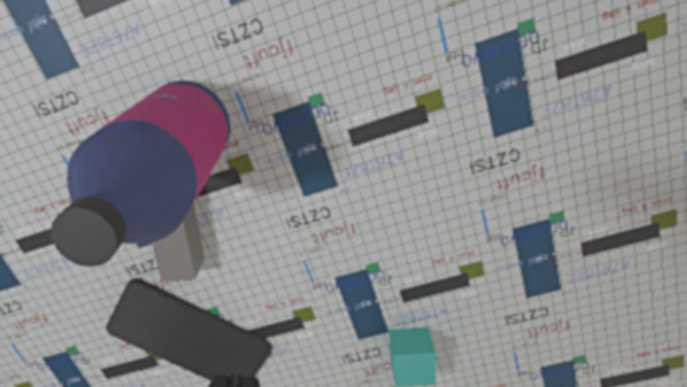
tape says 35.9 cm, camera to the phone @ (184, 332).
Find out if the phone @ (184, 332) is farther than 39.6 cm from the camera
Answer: No.
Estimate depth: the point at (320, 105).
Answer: Around 30.7 cm.
